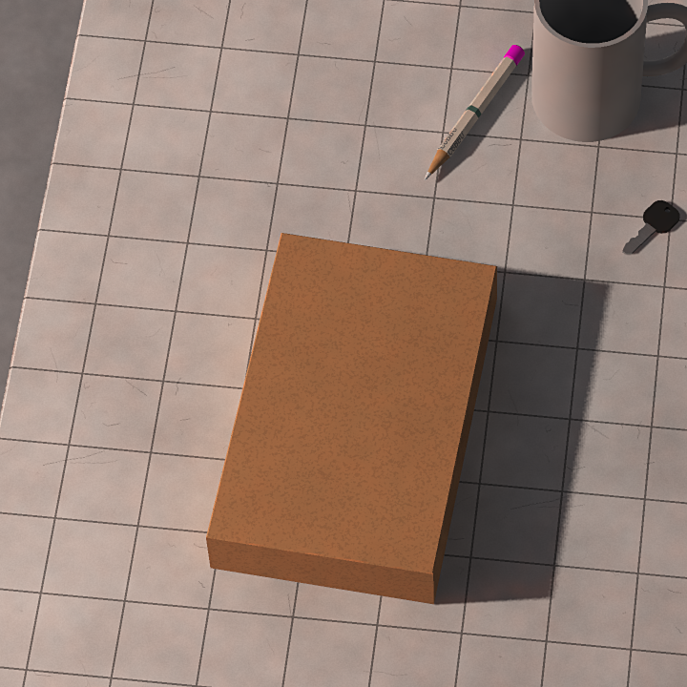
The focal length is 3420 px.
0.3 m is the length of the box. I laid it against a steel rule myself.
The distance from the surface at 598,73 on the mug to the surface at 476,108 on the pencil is 0.14 m.
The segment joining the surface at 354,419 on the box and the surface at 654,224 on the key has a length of 0.34 m.
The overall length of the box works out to 0.3 m.
